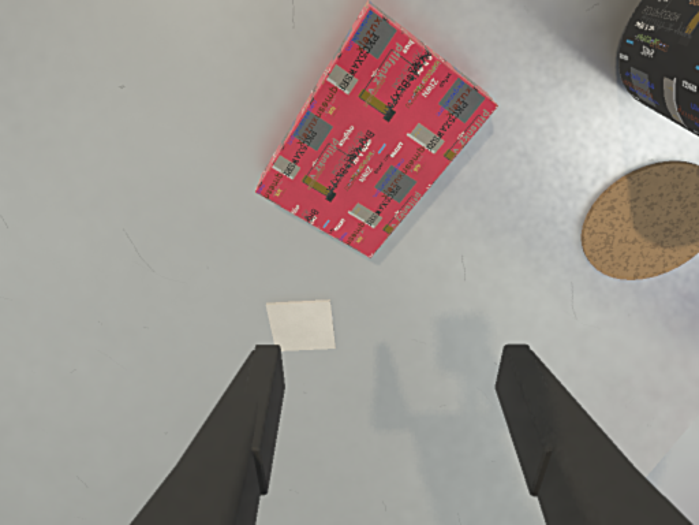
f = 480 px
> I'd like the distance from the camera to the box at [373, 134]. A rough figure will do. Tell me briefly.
The camera is 25 centimeters from the box at [373, 134].
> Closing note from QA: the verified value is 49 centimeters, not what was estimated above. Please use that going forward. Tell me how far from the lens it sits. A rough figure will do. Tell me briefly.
49 centimeters from the camera.
